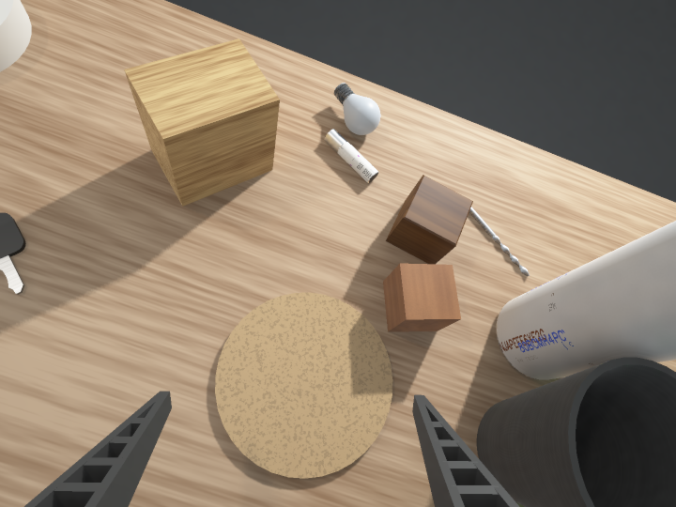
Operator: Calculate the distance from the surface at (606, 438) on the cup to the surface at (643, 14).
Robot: about 2132 mm
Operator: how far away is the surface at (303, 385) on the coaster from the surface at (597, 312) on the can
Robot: about 148 mm
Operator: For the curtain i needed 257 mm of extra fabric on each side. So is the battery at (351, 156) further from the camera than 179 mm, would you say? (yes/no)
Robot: yes
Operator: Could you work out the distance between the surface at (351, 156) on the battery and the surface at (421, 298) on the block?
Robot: about 112 mm
